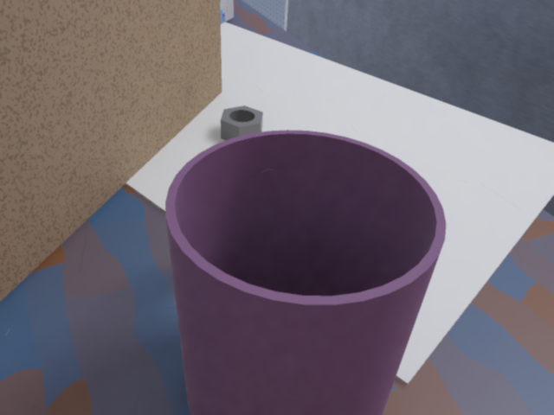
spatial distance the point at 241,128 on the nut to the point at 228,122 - 12 mm.
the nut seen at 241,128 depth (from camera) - 375 mm.
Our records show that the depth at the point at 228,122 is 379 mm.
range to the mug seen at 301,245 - 230 mm.
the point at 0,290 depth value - 250 mm.
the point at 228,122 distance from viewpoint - 379 mm.
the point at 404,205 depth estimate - 182 mm.
